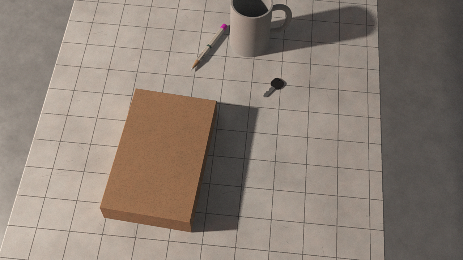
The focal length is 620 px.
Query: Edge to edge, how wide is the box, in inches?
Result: Approximately 5.5 in
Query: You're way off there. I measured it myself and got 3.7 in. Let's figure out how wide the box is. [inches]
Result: 3.7 in
